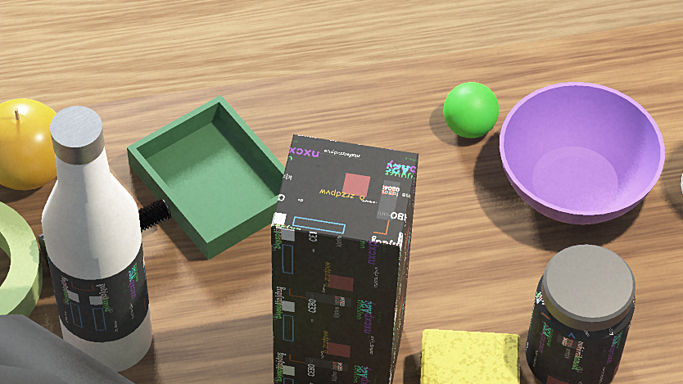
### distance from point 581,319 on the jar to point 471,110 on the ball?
Roughly 0.22 m.

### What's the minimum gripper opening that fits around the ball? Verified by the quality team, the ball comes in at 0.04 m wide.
According to the information above, 0.04 m.

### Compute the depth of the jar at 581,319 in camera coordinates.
The camera is 1.27 m from the jar at 581,319.

